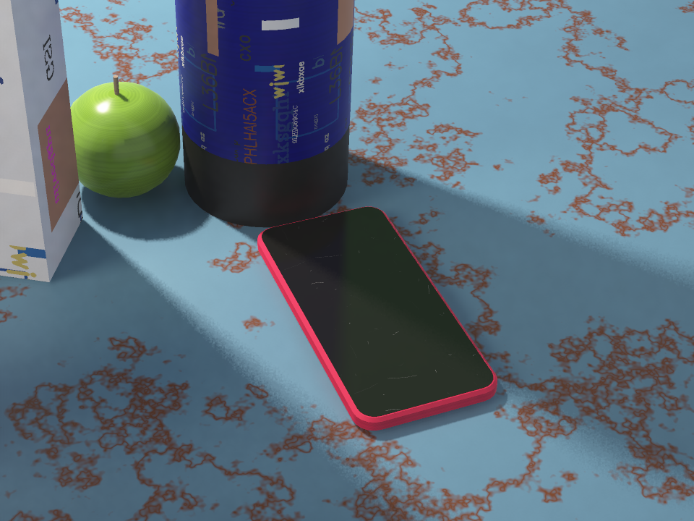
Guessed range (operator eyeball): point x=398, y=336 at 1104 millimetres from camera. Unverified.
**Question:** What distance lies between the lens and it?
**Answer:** 646 millimetres, roughly.

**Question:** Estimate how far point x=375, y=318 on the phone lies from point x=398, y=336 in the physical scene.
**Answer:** Just about 16 millimetres.

